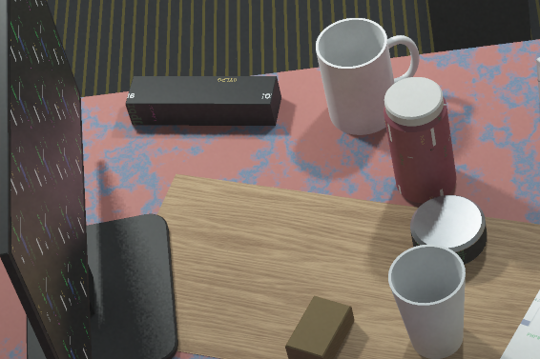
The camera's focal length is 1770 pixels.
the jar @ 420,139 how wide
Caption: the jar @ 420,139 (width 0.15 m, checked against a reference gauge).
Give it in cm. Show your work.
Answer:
Real span = 15.0 cm, as given
So the width is 15.0 cm.
